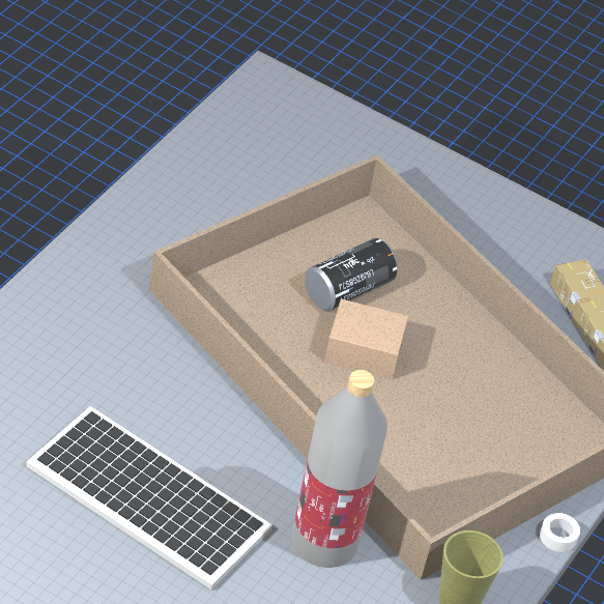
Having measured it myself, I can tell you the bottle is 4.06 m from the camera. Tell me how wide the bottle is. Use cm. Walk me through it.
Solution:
Distance = 406.0 cm (from the question)
Edge pixels: (307, 460), (375, 476)
Apparent size = √((375 − 307)² + (476 − 460)²) = 70 px
Focal length ≈ 2440 px
Actual size = distance × apparent size ÷ focal length = 406.0 × 70 ÷ 2440 = 11.6 cm
